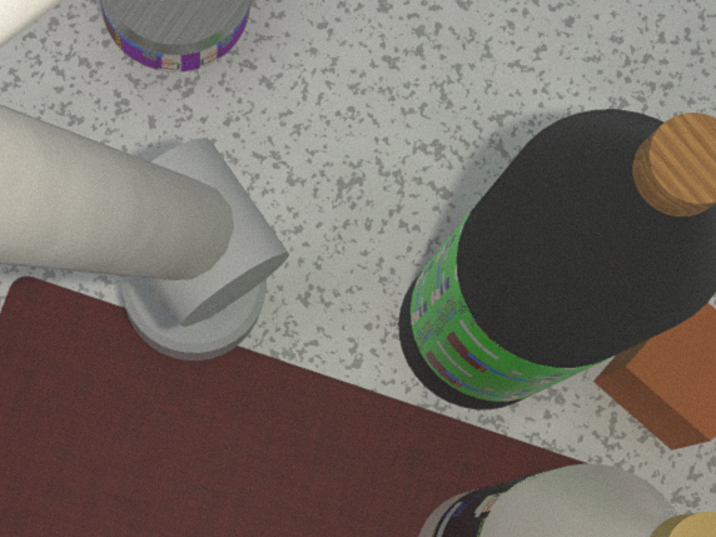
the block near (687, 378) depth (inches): 27
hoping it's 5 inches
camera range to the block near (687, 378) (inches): 27
